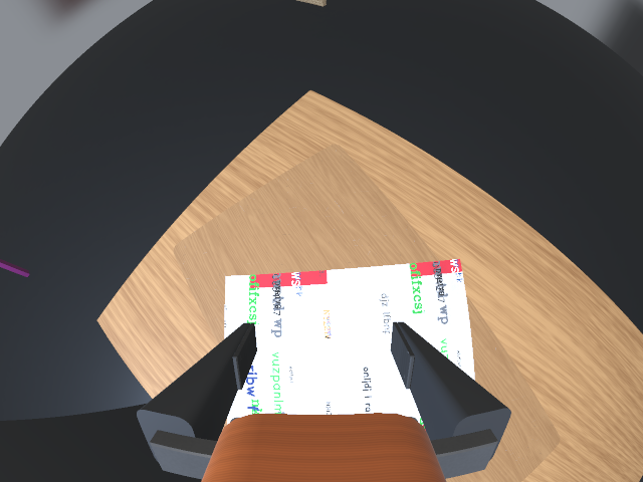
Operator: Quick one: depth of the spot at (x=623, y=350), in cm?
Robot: I'd estimate 27.6 cm.
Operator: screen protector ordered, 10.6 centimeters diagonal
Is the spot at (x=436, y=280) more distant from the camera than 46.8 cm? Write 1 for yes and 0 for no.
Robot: 0
